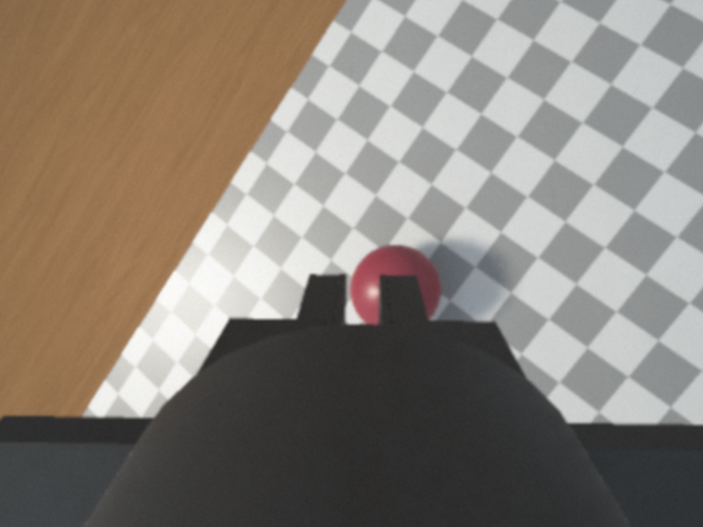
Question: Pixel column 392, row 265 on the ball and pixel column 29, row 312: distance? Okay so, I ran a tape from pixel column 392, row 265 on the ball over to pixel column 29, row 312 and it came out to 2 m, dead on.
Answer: 2 m

